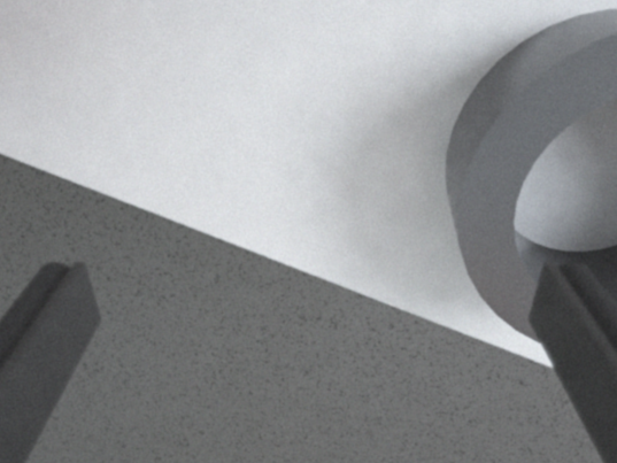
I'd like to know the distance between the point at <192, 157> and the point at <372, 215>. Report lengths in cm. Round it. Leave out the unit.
8
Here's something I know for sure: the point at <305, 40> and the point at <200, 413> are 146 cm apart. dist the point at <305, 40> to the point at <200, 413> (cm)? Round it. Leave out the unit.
146
